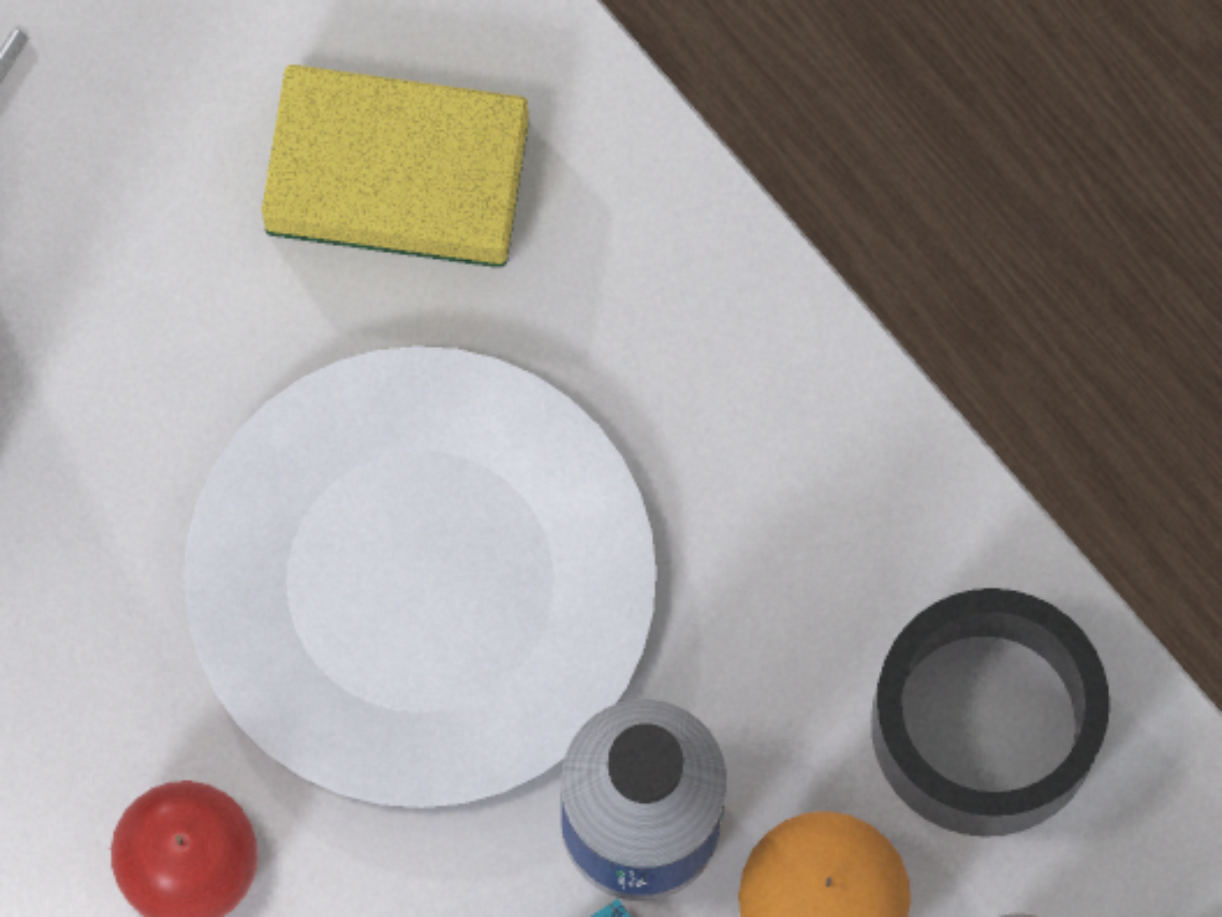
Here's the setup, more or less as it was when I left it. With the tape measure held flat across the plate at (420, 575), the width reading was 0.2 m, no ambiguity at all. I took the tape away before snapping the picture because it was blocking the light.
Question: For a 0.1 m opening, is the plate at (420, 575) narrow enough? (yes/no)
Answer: no

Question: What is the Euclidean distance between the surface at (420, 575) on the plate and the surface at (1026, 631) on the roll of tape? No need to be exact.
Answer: 0.3 m

